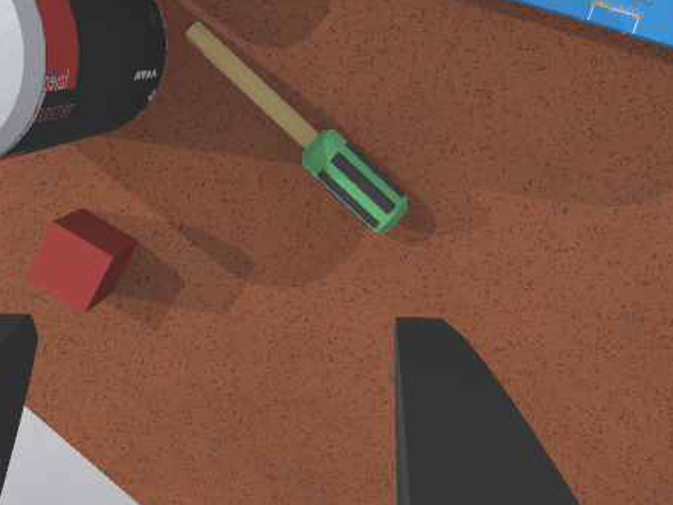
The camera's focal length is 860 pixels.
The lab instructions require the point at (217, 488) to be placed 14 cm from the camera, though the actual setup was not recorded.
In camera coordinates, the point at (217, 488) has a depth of 38.9 cm.
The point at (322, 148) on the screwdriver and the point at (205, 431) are 14.3 cm apart.
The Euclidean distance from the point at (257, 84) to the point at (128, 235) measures 8.9 cm.
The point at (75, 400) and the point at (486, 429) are 32.8 cm apart.
